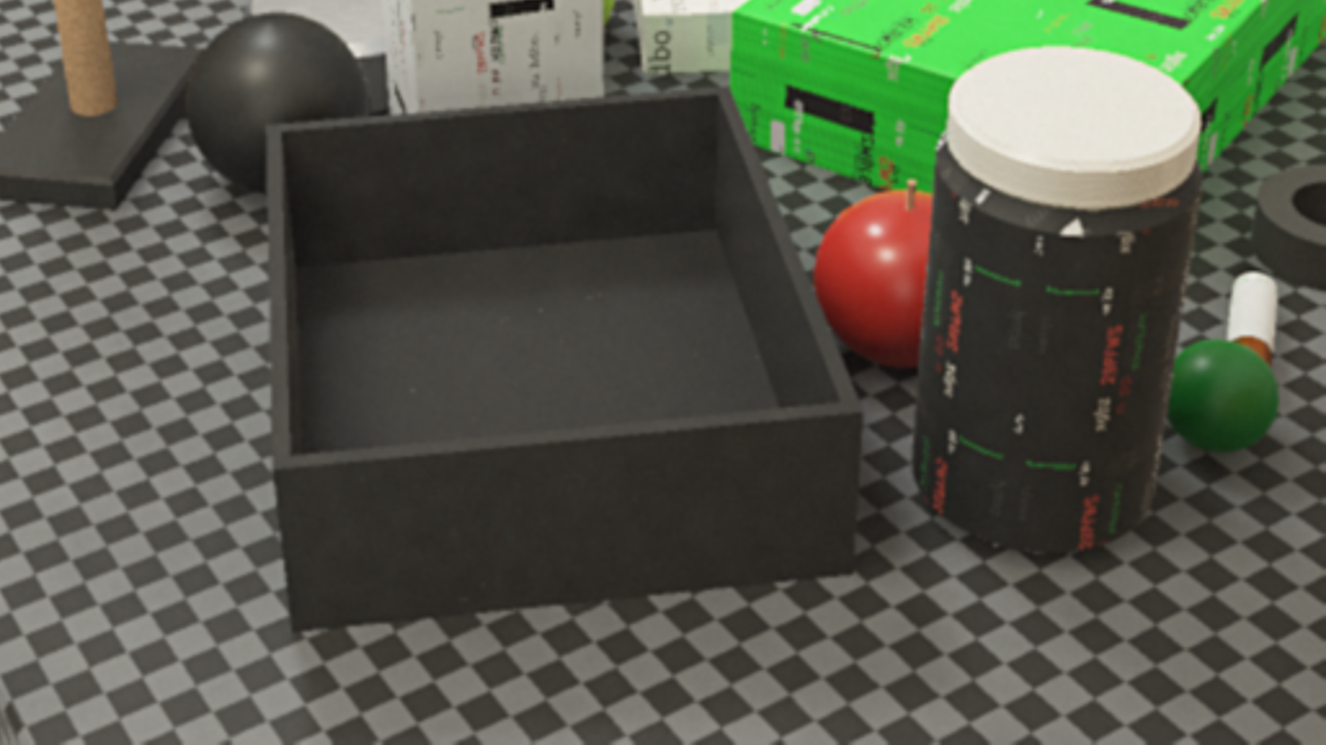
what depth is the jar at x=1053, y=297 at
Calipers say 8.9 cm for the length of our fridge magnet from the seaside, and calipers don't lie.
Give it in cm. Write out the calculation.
Physical size ~ 14.7 cm
Edges: (1036, 553), (1078, 49)
Apparent size = sqrt((1078 - 1036)**2 + (553 - 49)**2) = 506 px
Focal length ~ 2090 px
Distance = focal length * physical size / apparent size = 2090 * 14.7 / 506 = 60.7 cm
